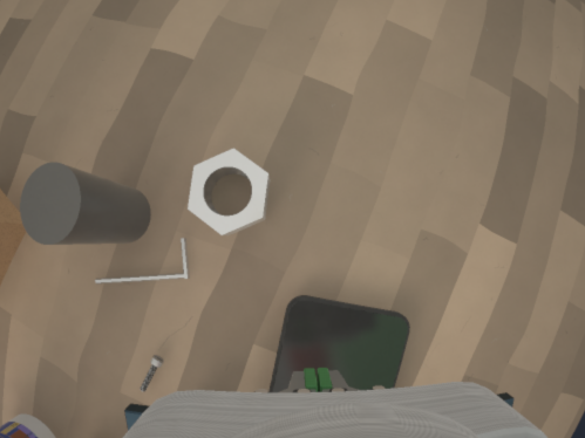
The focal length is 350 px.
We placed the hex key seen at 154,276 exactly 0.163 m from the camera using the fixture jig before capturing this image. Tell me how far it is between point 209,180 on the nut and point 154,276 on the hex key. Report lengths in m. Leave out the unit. 0.055
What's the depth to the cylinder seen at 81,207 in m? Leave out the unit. 0.103
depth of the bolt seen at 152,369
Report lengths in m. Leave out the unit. 0.158
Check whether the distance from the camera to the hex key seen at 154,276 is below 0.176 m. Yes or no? Yes
